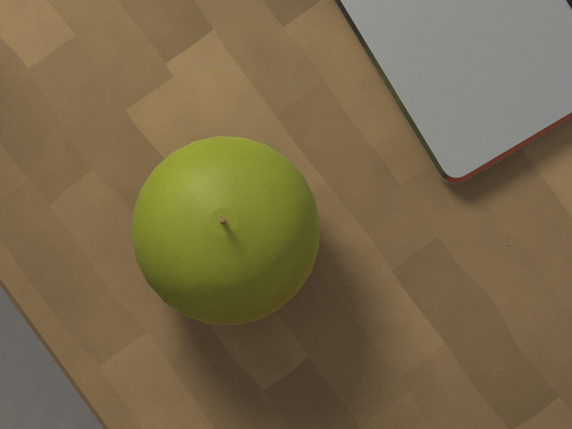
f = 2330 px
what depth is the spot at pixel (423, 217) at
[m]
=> Around 1.071 meters.
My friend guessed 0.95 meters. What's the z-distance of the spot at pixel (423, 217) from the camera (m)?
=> Depth: 1.071 meters.
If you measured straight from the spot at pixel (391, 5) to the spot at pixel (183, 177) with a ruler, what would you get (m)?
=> Around 0.139 meters.
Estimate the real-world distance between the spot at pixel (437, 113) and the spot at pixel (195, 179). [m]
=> Approximately 0.129 meters.
